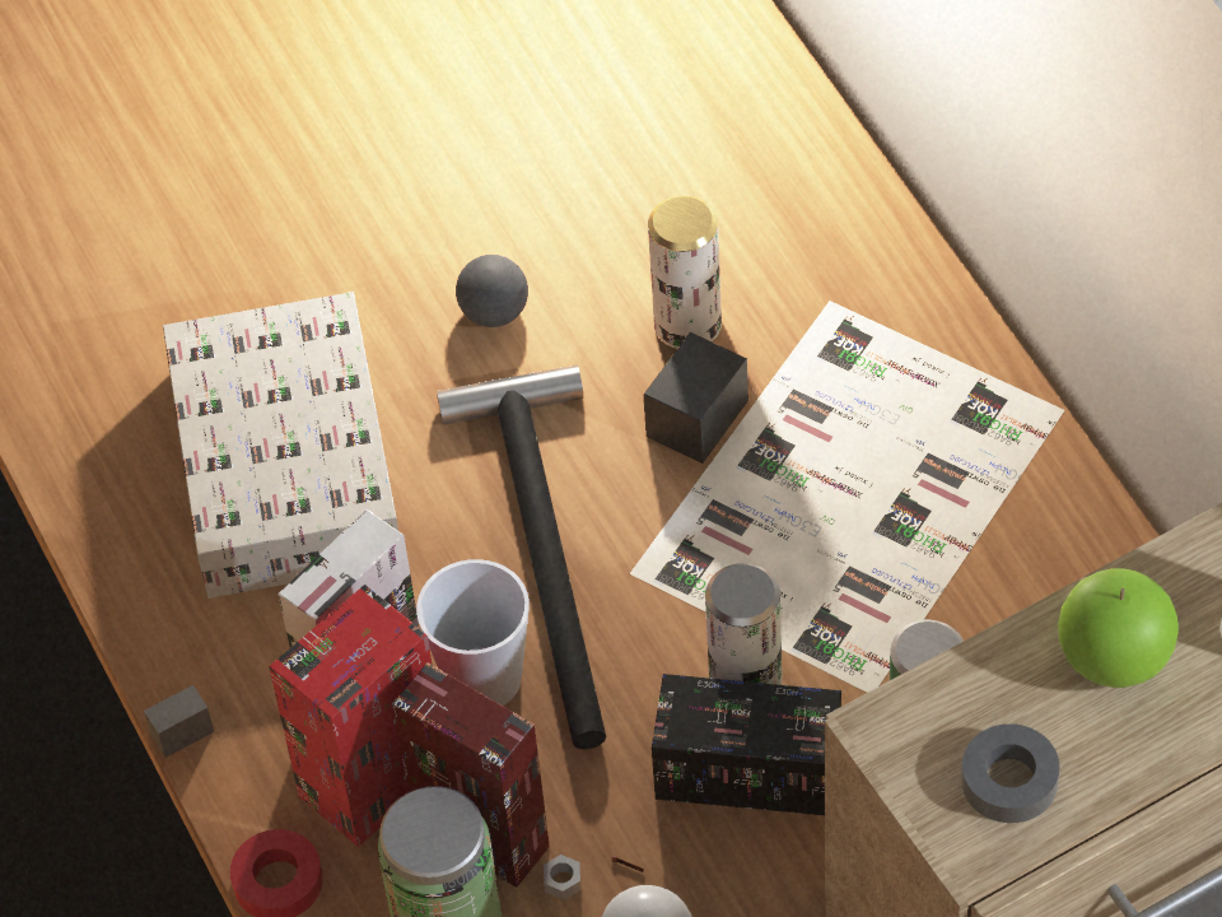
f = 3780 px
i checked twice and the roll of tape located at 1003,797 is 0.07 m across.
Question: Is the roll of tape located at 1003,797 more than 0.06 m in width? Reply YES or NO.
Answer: YES

